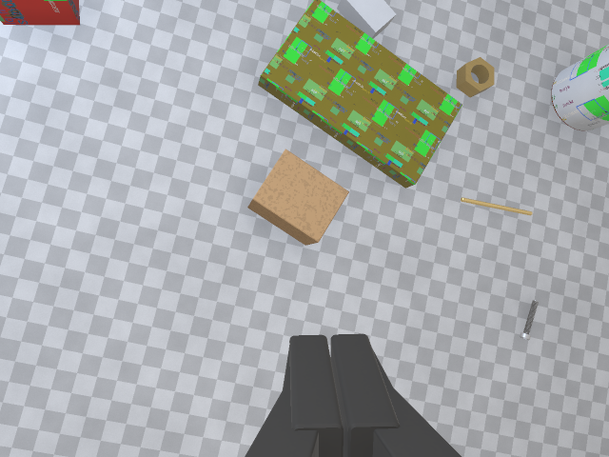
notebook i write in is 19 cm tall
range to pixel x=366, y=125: 41 cm.
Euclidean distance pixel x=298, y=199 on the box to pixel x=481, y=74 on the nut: 26 cm.
